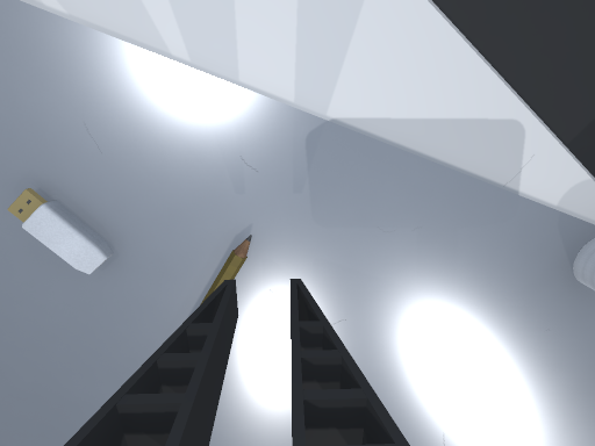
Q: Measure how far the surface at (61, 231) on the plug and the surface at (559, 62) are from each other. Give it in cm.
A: 106.4 cm
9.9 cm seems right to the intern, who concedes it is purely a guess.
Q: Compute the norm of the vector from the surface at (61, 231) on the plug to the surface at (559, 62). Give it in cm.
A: 106.4 cm
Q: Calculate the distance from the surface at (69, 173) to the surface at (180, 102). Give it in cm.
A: 6.1 cm
